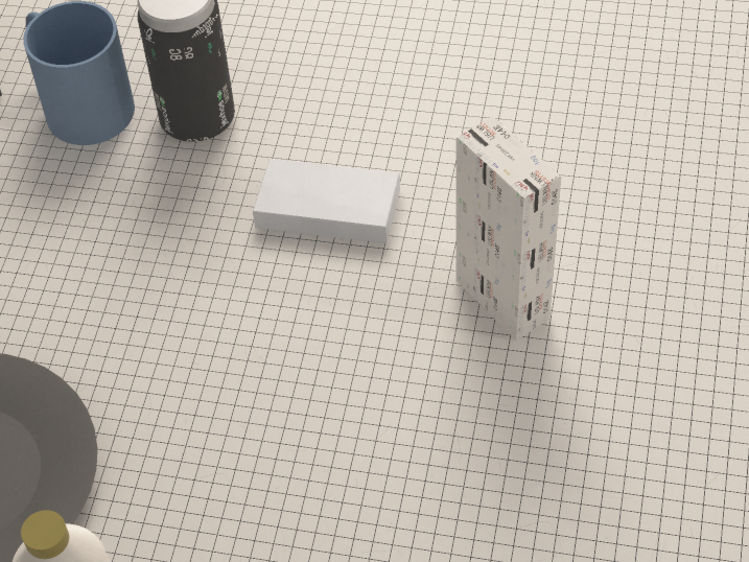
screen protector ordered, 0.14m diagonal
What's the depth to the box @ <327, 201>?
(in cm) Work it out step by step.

Real size ≈ 12.0 cm
Edge pixels: (259, 192), (395, 208)
Size in the image = √((395 − 259)² + (208 − 192)²) = 137 px
Focal length ≈ 1610 px
Distance = focal length × real size ÷ size in the image = 1610 × 12.0 ÷ 137 = 141.0 cm
